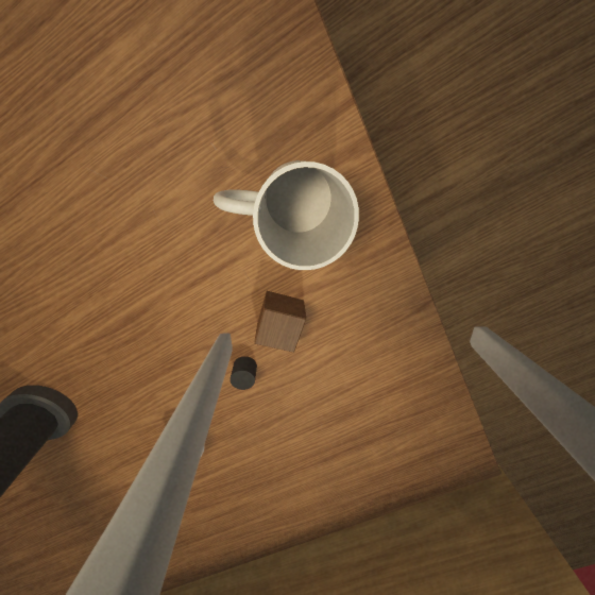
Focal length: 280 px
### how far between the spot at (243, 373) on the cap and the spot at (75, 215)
25.3 centimetres

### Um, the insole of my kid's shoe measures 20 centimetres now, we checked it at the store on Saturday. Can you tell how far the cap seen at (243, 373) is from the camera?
36 centimetres

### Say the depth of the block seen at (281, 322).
30.8 centimetres

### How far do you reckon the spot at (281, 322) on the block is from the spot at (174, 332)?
15.1 centimetres

